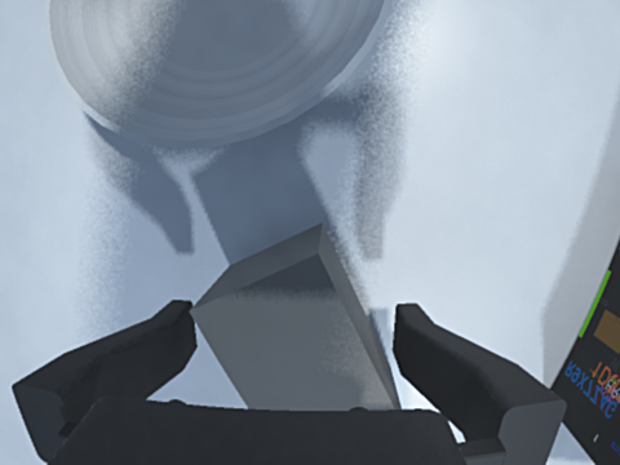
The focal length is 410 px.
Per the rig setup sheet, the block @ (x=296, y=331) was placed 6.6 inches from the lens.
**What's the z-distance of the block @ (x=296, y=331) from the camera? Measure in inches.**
6.6 inches

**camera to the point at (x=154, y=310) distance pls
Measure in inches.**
Around 9.9 inches

